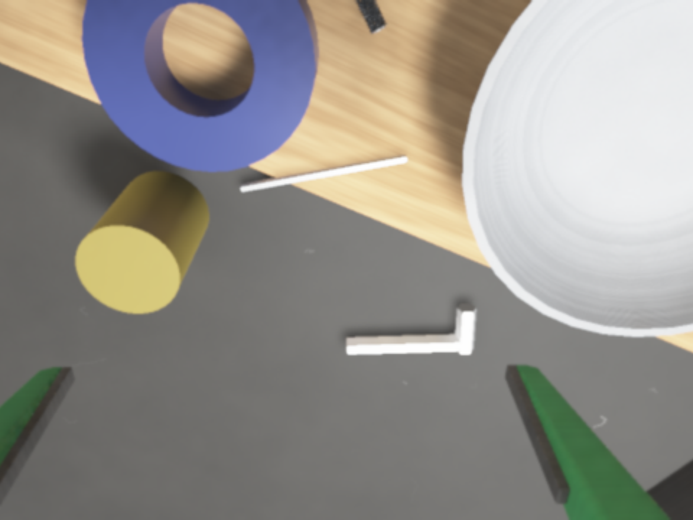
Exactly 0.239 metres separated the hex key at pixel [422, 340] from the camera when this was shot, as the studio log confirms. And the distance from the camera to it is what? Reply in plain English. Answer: The camera is separated from the hex key at pixel [422, 340] by 0.239 metres.
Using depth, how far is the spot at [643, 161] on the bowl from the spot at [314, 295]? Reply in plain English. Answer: The straight-line distance between the spot at [643, 161] on the bowl and the spot at [314, 295] is 0.128 metres.
